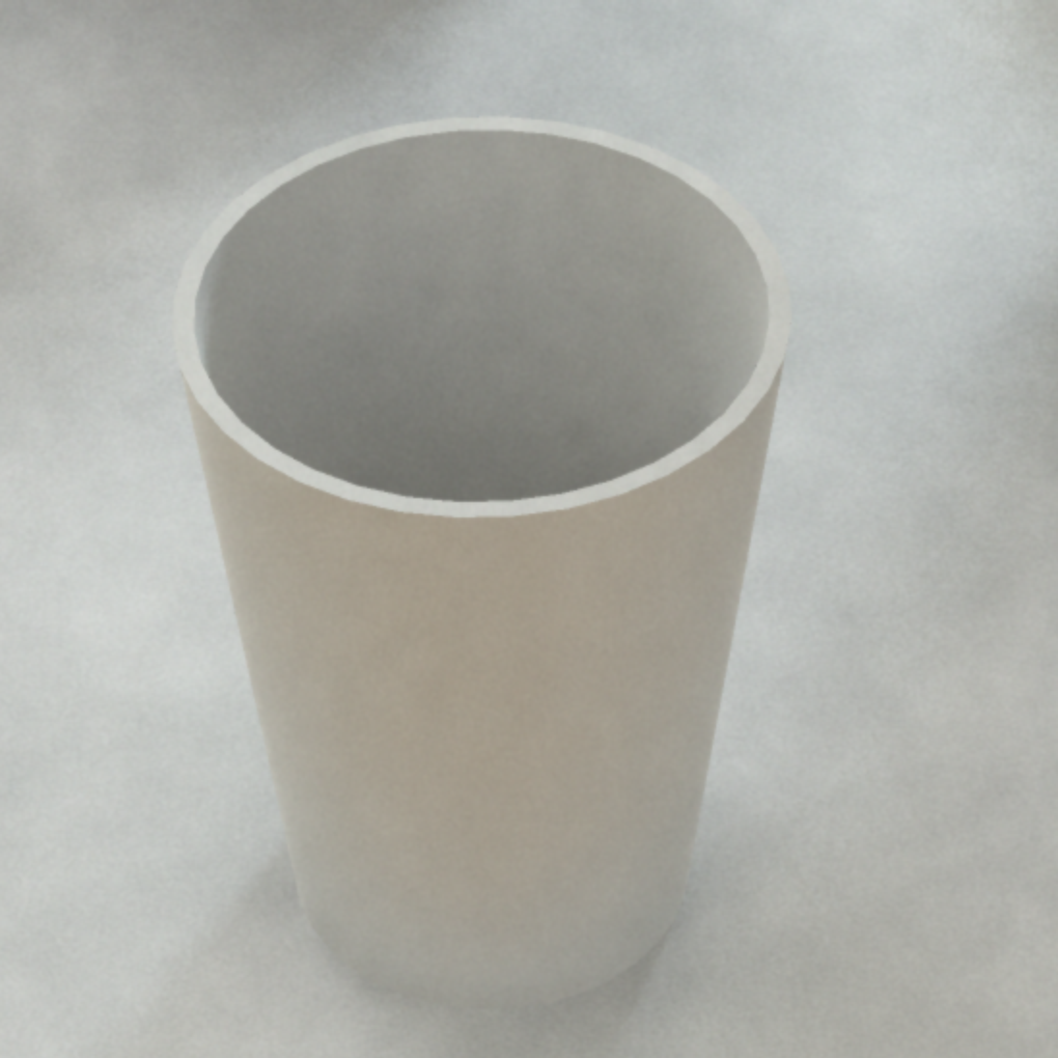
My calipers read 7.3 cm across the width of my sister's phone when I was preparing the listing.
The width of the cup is 7.5 cm.
